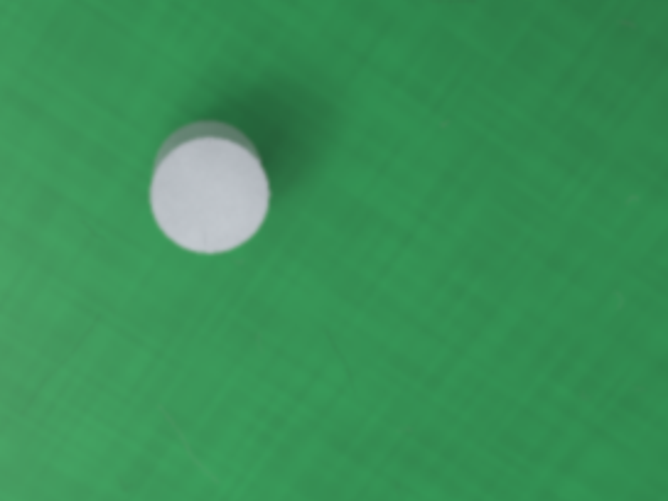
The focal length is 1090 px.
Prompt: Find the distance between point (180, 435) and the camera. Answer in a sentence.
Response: I'd estimate 28.4 centimeters.

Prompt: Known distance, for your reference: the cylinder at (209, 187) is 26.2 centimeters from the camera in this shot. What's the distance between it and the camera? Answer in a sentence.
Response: It's 26.2 centimeters away.

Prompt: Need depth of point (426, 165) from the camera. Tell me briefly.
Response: 29.4 centimeters.

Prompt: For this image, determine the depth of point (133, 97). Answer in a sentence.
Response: The depth is 27.8 centimeters.

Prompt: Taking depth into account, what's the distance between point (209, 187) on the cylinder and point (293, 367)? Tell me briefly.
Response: 6.6 centimeters

